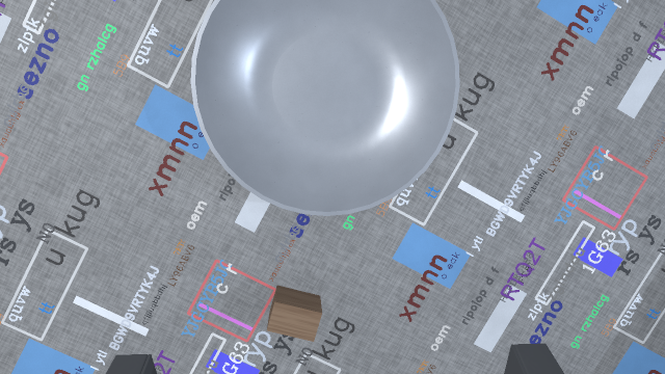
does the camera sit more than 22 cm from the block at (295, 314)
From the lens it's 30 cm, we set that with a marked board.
yes

